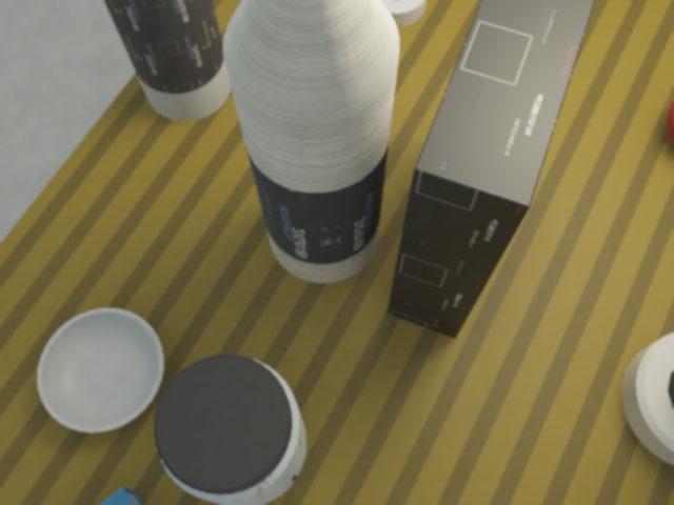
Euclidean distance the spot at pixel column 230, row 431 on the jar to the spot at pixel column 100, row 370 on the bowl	17 cm
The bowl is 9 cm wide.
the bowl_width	9 cm
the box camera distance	33 cm
